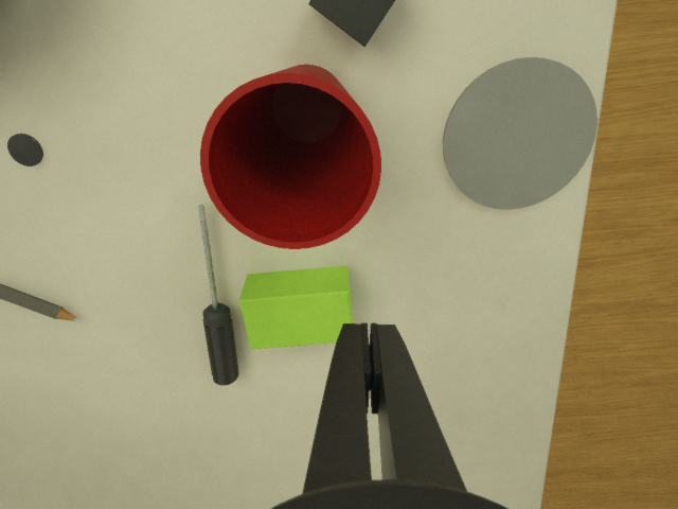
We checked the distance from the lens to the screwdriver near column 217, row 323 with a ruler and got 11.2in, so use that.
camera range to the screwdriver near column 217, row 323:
11.2in
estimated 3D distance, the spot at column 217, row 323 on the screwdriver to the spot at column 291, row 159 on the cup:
4.6in
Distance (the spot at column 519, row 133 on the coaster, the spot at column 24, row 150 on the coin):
10.3in
